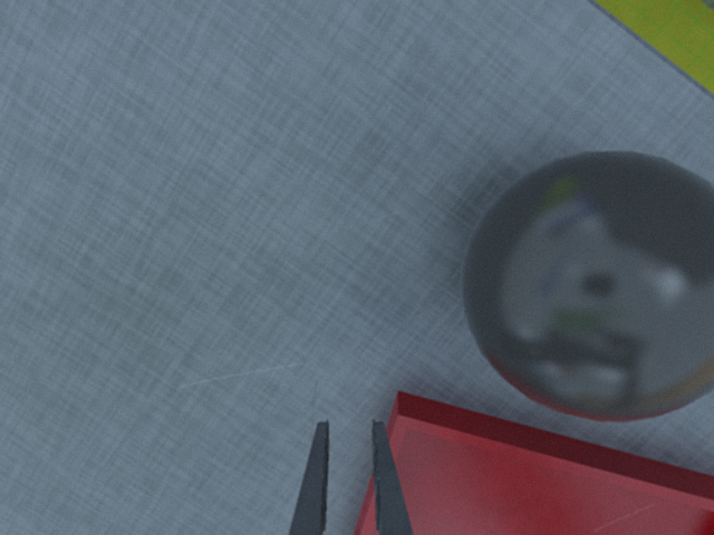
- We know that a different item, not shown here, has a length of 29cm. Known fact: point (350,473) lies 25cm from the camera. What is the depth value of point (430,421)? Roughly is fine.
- The distance between the lens and point (430,421) is 22cm.
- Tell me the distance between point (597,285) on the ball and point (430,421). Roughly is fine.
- The distance from point (597,285) on the ball to point (430,421) is 11cm.
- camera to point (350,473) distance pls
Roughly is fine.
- Point (350,473) is at a depth of 25cm.
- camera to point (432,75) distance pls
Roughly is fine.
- The depth of point (432,75) is 20cm.
